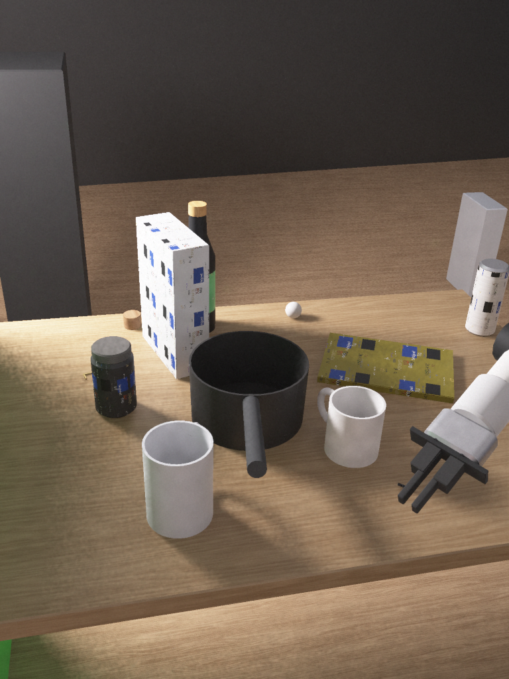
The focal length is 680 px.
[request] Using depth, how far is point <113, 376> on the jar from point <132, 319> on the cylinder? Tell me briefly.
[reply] Straight line: 268 mm.
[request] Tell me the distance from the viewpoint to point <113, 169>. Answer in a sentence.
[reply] The depth is 4273 mm.
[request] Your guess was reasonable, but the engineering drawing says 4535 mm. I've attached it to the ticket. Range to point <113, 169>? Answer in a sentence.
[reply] It's 4535 mm away.
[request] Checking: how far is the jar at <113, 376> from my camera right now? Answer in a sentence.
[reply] The camera is 1008 mm from the jar at <113, 376>.
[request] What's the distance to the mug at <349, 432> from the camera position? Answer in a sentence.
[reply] It's 943 mm away.
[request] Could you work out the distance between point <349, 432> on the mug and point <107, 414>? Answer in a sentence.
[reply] I get 372 mm.
